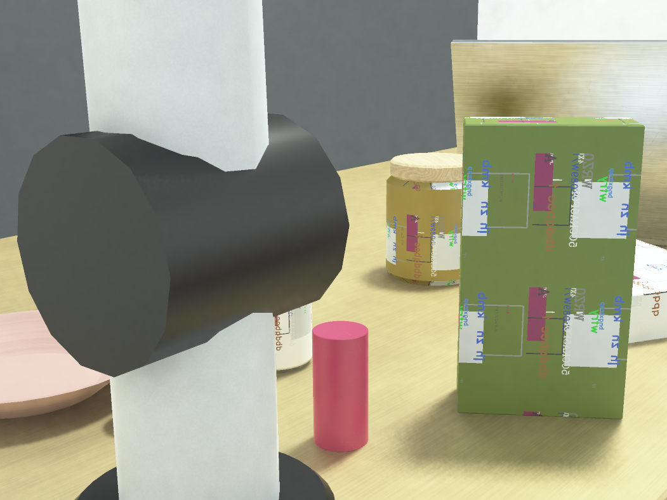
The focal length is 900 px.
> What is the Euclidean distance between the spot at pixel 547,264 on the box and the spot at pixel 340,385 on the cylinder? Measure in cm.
13.7 cm
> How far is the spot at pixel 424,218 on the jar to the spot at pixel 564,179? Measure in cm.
28.4 cm
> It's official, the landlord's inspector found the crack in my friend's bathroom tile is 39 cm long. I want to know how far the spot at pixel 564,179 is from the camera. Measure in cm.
49.9 cm
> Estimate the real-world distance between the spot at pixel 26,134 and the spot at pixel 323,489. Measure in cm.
269.1 cm
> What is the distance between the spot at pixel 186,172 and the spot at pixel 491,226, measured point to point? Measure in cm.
24.8 cm
